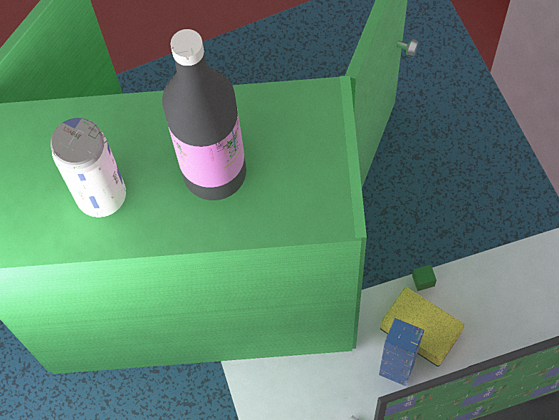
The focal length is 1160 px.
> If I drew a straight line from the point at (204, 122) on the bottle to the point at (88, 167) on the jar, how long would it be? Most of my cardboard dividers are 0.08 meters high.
0.144 meters.
